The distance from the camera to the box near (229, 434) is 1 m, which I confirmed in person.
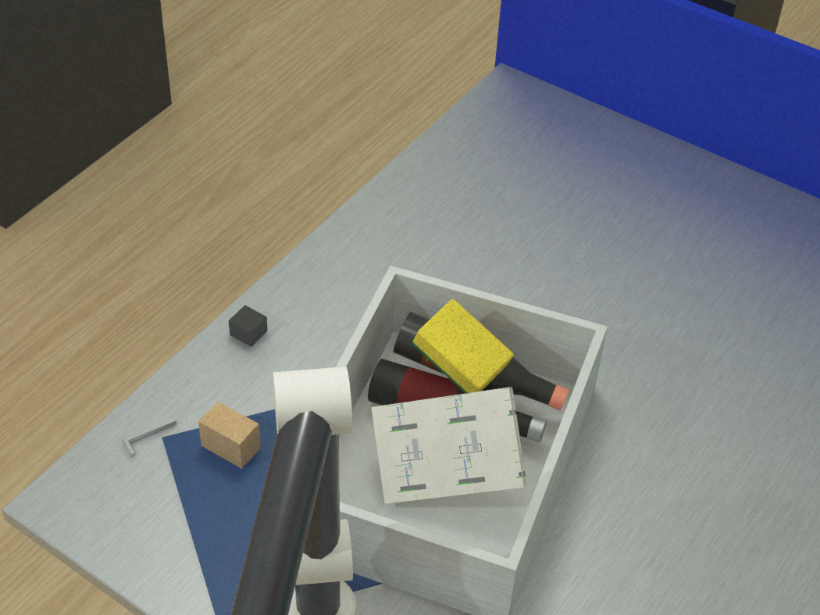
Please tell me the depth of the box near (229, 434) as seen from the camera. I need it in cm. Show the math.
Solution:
Distance from the camera ≈ 100.0 cm, as given
No estimate is needed, so the answer is 100.0 cm.
